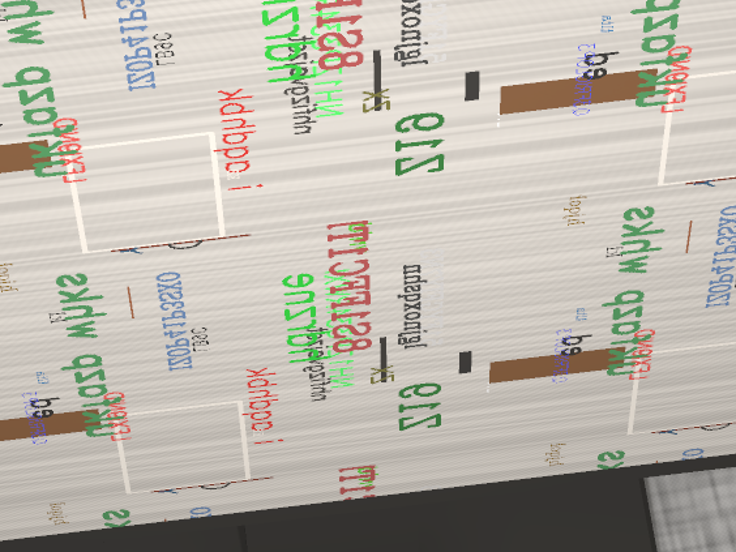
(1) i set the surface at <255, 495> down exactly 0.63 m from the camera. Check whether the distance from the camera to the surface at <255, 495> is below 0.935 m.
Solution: yes
